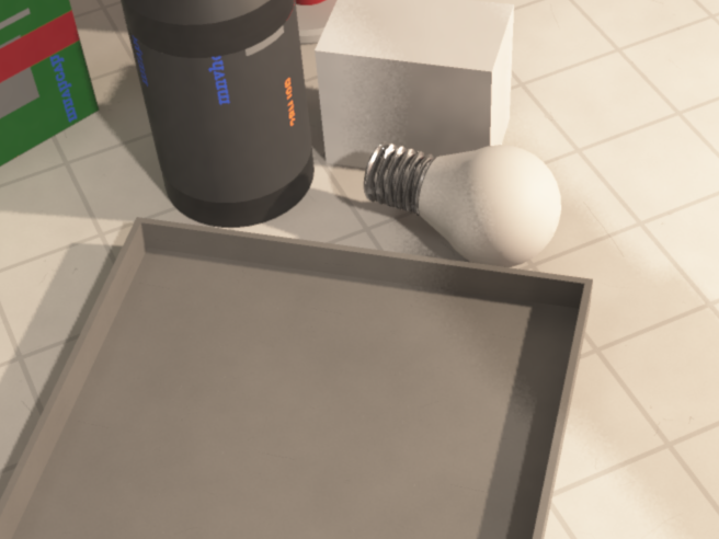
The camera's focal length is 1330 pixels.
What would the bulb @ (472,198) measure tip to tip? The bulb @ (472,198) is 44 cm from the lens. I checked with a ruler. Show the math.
Distance from the camera = 44.0 cm (given)
Edges: (373, 202), (560, 207)
Size in the image = sqrt((560 - 373)**2 + (207 - 202)**2) = 187 px
Actual size = distance from the camera * size in the image / focal length = 44.0 * 187 / 1330 = 6.2 cm
